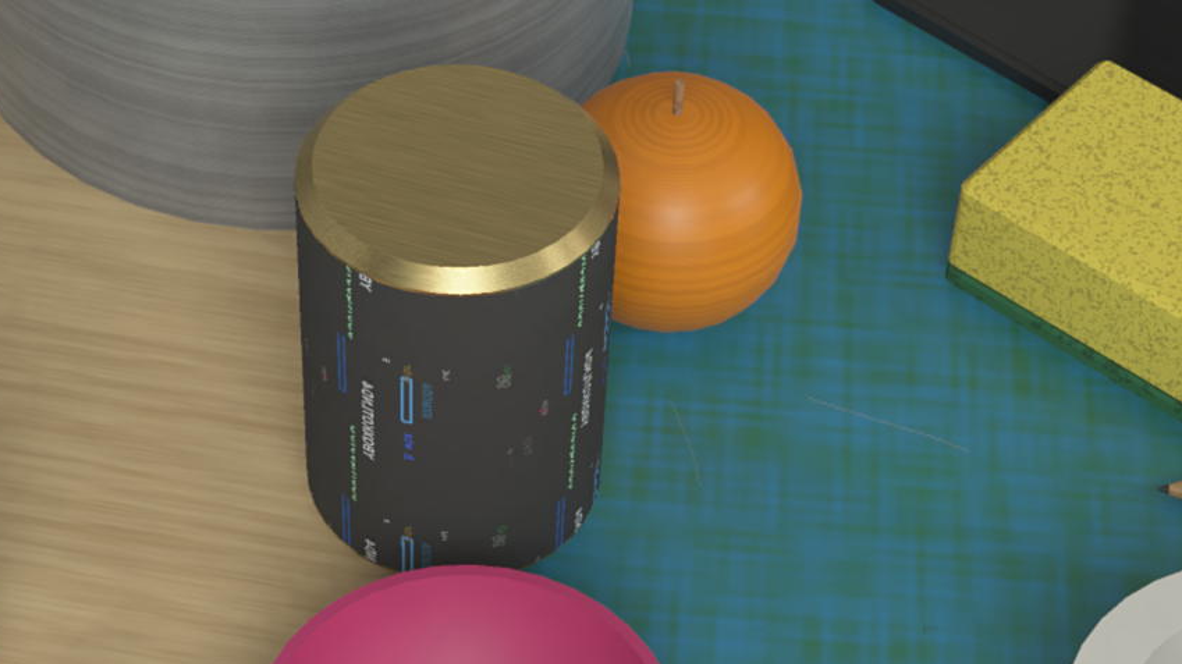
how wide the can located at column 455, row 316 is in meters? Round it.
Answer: 0.07 meters
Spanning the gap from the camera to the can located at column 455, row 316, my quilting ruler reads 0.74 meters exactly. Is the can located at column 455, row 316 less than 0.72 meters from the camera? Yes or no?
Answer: no
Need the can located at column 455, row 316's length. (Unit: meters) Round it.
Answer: 0.13 meters
